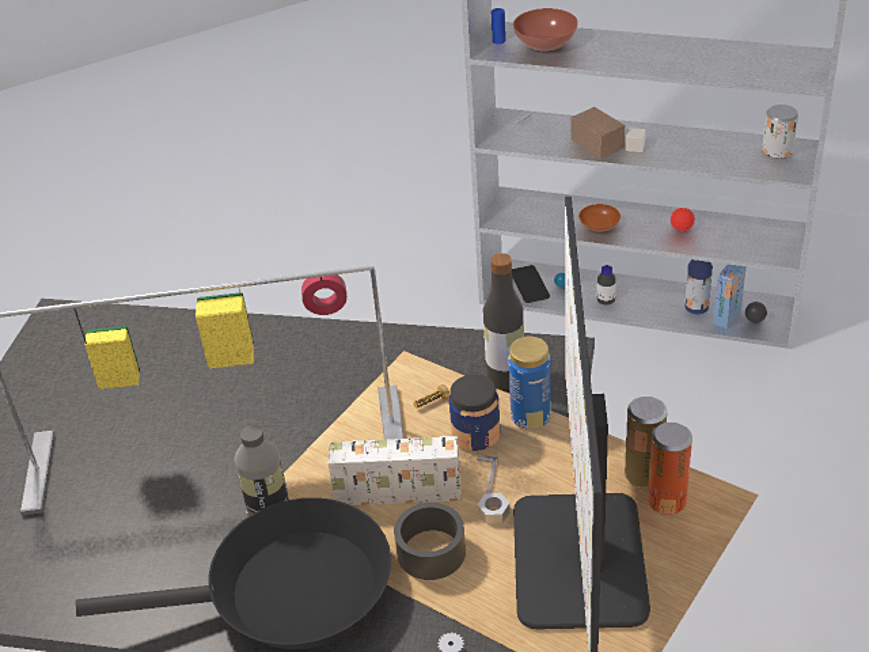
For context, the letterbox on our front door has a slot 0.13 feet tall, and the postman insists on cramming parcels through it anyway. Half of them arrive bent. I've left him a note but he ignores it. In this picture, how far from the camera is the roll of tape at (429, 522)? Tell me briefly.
Estimated at 5.6 feet.

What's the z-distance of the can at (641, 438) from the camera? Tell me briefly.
The camera is 5.6 feet from the can at (641, 438).

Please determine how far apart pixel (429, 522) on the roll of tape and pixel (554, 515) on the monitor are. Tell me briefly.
They're about 0.6 feet apart.

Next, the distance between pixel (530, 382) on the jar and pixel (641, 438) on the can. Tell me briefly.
Estimated: 0.6 feet.

